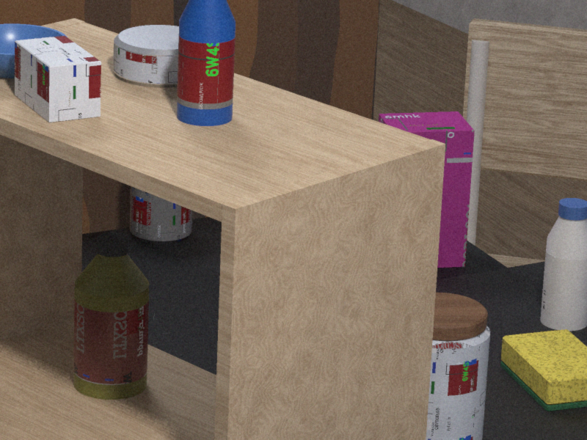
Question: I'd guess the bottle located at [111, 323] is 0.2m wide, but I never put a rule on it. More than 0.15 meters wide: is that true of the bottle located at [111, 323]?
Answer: nope

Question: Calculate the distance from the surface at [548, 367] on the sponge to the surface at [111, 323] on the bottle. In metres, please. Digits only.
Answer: 0.42

